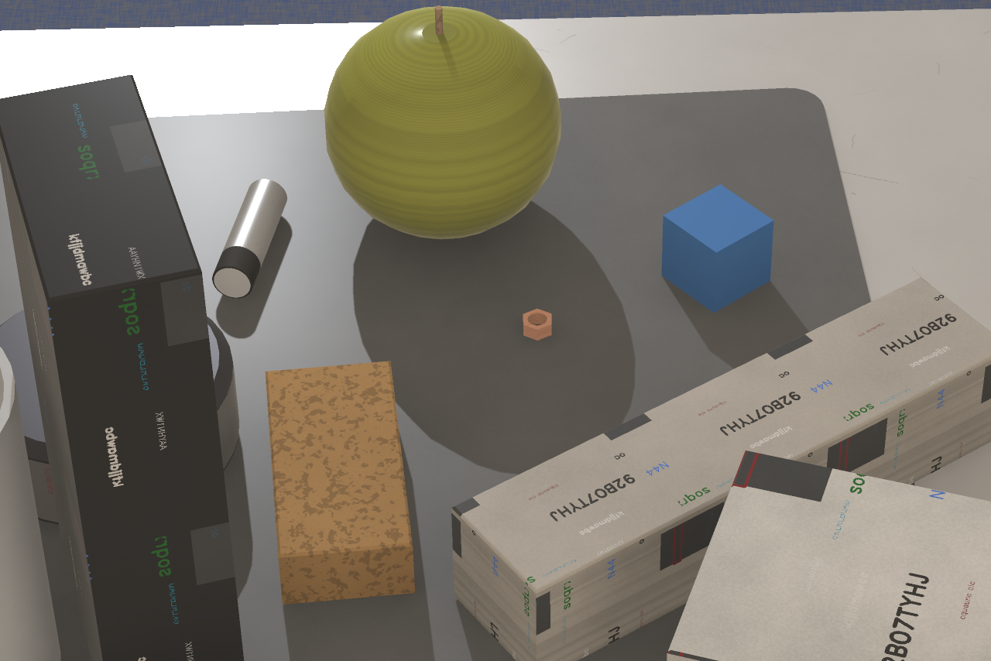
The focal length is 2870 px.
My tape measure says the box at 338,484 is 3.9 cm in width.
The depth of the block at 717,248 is 93.6 cm.
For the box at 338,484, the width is 3.9 cm.
